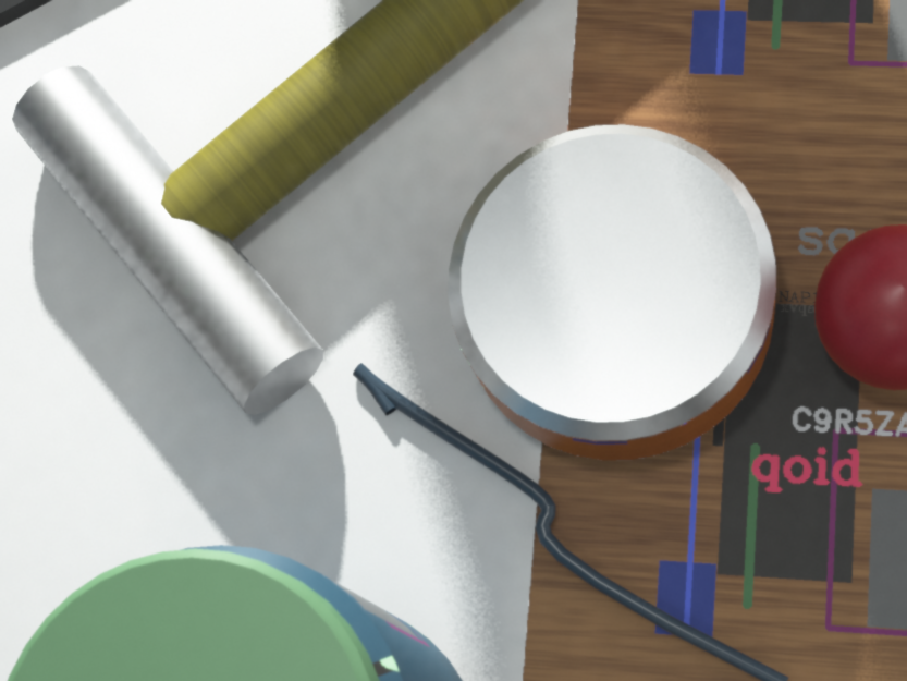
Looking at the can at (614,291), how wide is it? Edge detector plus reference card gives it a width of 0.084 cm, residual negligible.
That 0.084 cm doesn't fit this picture. I'd estimate 0.084m.
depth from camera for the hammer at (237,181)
0.486m
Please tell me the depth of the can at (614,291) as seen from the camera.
0.455m
